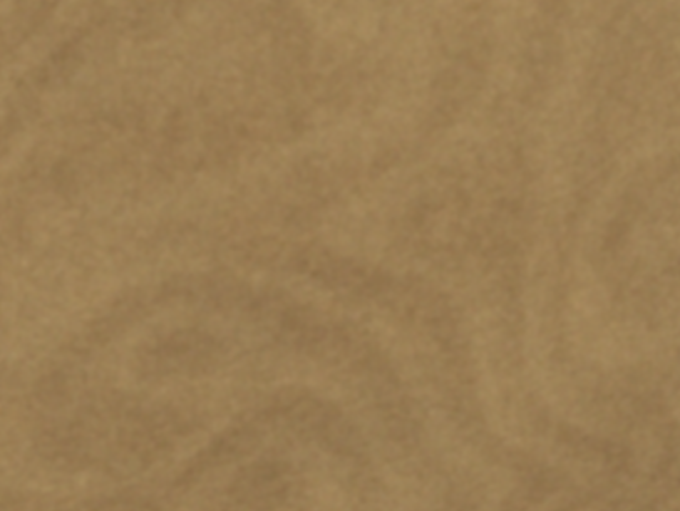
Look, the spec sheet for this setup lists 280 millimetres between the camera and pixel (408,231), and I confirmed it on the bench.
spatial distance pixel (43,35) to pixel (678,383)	163 millimetres
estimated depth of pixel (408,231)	280 millimetres
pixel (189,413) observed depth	296 millimetres
